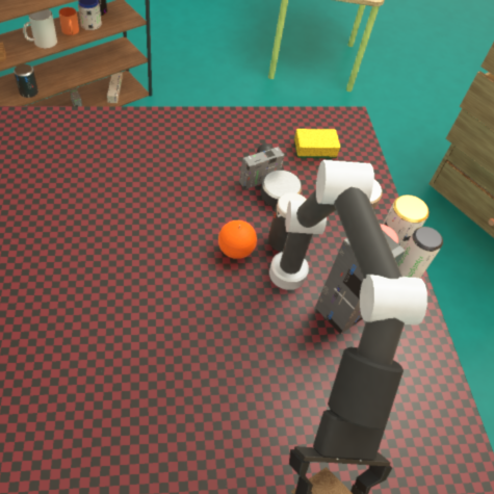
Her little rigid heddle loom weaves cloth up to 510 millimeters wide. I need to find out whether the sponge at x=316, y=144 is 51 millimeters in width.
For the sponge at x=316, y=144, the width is 67 millimeters.
